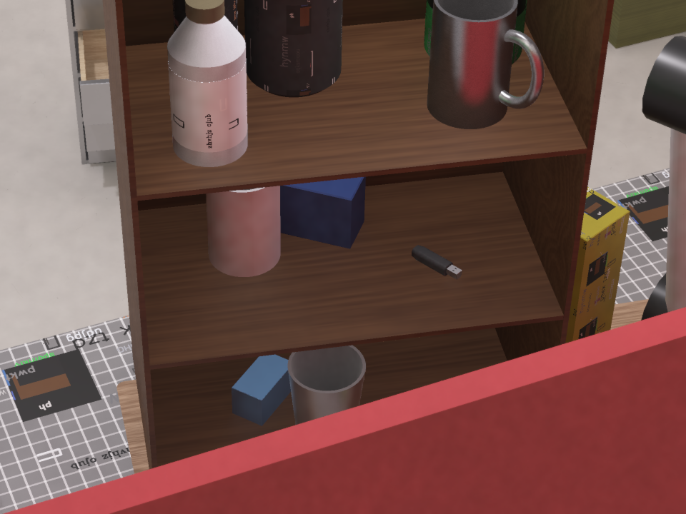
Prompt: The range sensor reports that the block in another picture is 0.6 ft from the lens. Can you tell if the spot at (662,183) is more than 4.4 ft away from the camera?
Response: Yes.

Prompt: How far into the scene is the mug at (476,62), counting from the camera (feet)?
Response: 4.6

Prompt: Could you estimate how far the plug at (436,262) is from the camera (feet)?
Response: 5.2

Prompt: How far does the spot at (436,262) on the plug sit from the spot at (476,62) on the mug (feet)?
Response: 0.8

